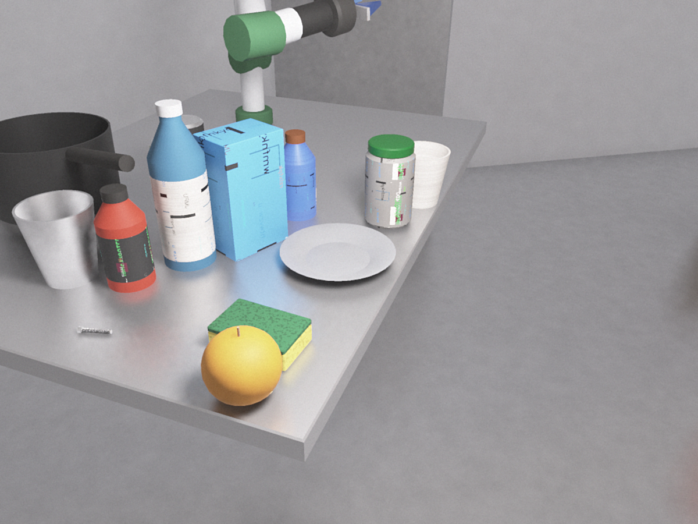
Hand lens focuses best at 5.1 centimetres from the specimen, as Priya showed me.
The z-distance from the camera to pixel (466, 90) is 328.8 centimetres.
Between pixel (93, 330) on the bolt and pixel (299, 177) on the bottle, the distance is 36.3 centimetres.
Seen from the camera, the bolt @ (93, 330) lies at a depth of 66 centimetres.
